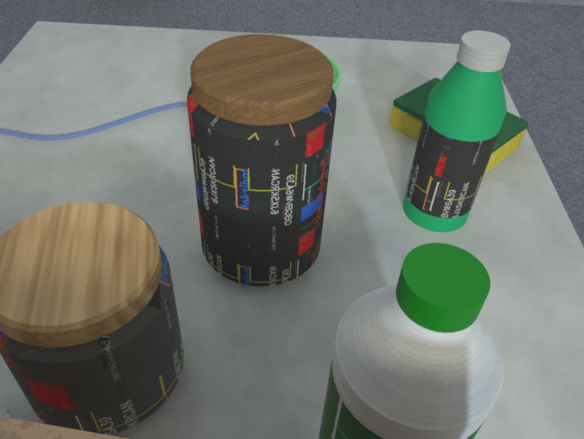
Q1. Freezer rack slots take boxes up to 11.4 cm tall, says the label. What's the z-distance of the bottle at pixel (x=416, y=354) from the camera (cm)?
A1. 19.3

